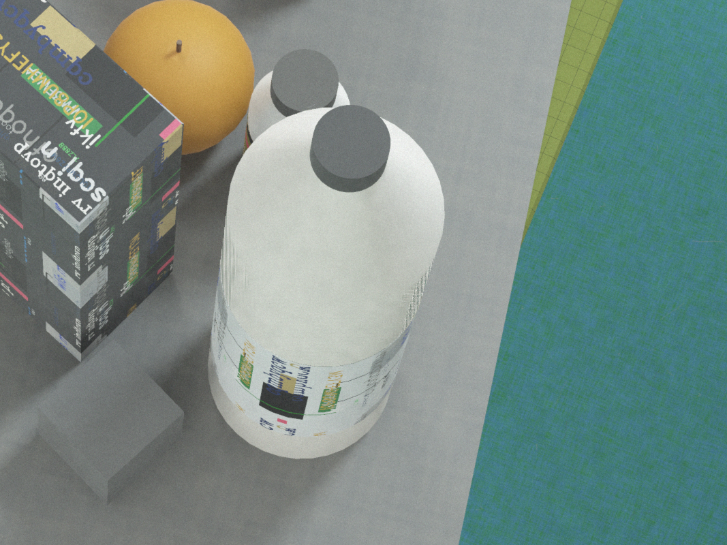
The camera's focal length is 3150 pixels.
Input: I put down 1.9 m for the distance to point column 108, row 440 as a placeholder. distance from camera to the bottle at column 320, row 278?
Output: Roughly 1.2 m.
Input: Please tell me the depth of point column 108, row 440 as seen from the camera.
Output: Somewhere near 1.4 m.
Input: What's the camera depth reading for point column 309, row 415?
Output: About 1.4 m.
